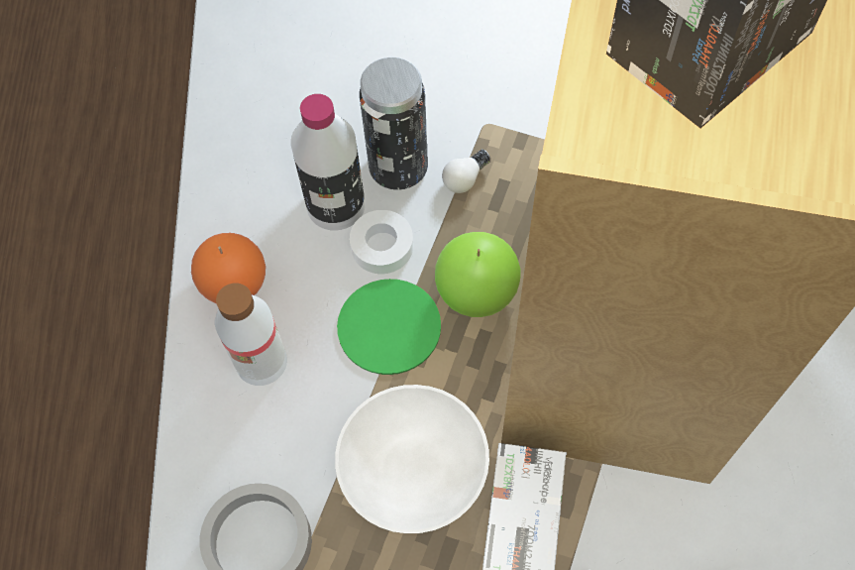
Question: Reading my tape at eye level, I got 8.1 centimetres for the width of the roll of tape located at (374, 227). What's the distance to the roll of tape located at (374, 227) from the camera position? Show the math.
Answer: Real span = 8.1 cm (from the question)
Endpoints: (350, 241), (412, 241)
Apparent span = 412 − 350 = 62 px
Focal length ≈ 1020 px
Distance = focal length × real span ÷ apparent span = 1020 × 8.1 ÷ 62 = 133.3 cm
